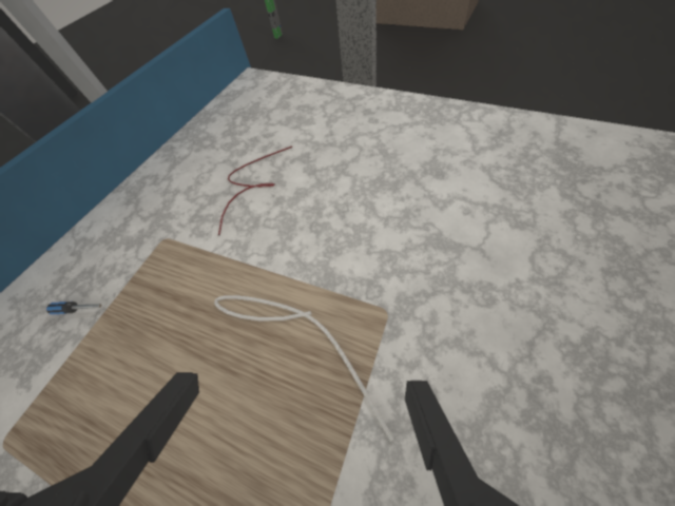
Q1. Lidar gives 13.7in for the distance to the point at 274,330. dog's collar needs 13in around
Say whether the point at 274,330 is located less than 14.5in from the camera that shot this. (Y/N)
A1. Y

